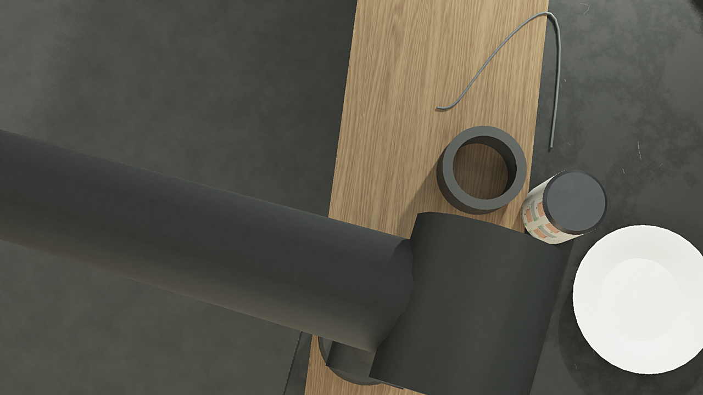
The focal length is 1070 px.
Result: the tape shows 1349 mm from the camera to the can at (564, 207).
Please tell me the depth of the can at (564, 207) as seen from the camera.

1349 mm from the camera.

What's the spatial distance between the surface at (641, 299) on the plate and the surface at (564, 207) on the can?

It comes to 213 mm.

